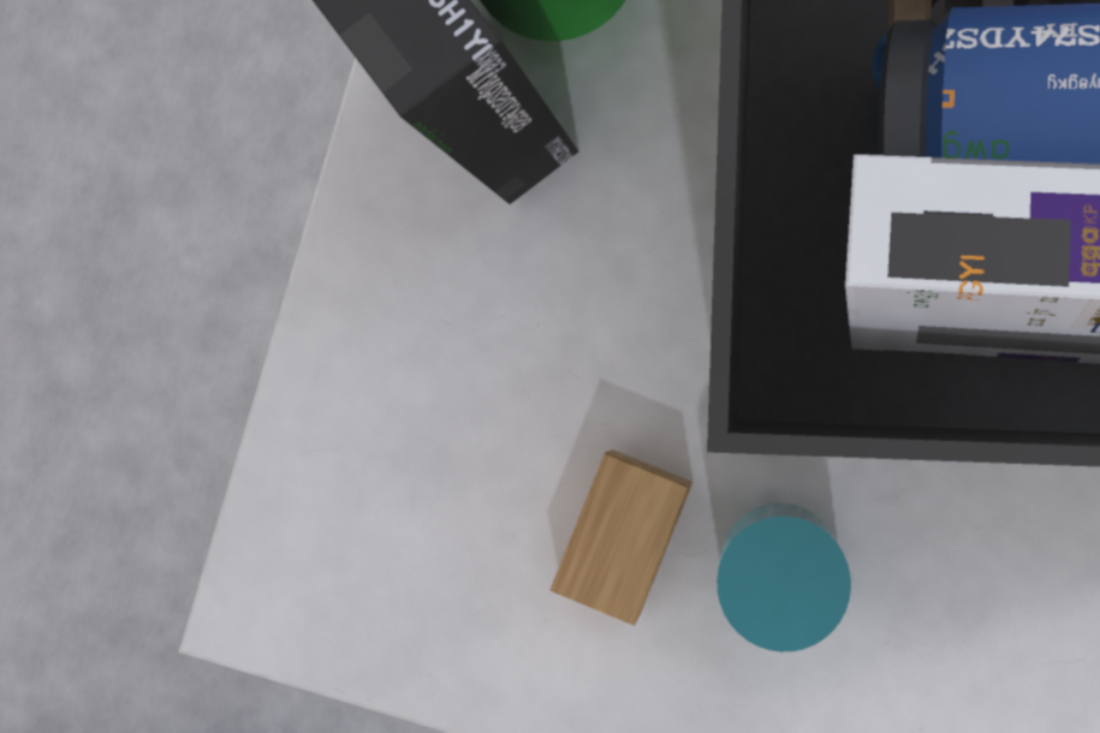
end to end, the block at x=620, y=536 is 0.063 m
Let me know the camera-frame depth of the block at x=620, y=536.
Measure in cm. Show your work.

Physical size: about 6.3 cm (given)
Opposite edges: (592, 607), (650, 465)
Apparent size = sqrt((650 - 592)^2 + (607 - 465)^2) = 153 px
Focal length: about 1310 px
Depth = focal length * physical size / apparent size = 1310 * 6.3 / 153 = 53.9 cm
